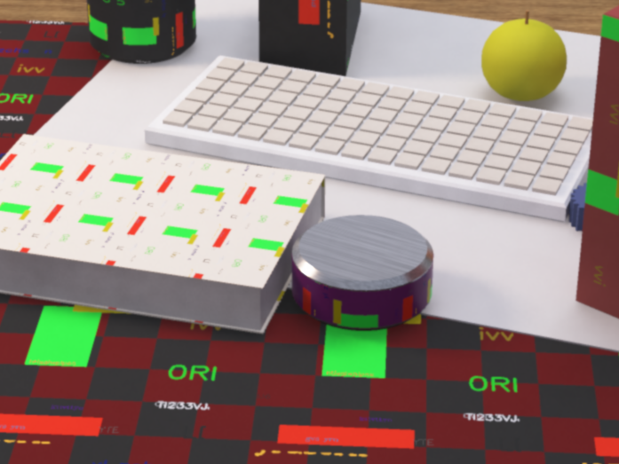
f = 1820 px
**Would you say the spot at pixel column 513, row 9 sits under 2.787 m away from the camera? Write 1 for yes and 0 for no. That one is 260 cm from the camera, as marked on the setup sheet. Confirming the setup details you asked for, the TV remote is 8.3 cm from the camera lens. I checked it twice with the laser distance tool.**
1.

